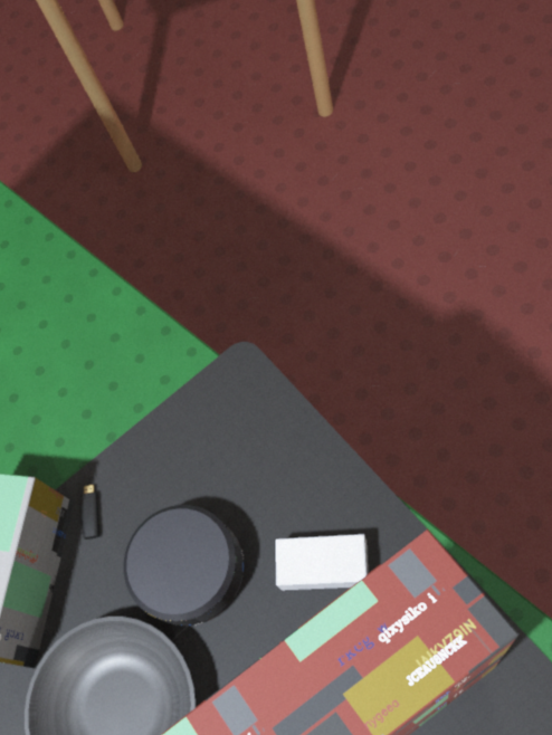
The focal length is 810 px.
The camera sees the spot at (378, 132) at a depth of 153.7 centimetres.
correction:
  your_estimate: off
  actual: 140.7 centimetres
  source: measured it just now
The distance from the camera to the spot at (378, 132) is 140.7 centimetres.
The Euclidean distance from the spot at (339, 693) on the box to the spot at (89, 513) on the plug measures 29.2 centimetres.
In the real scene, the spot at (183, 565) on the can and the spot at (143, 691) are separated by 8.9 centimetres, point to point.
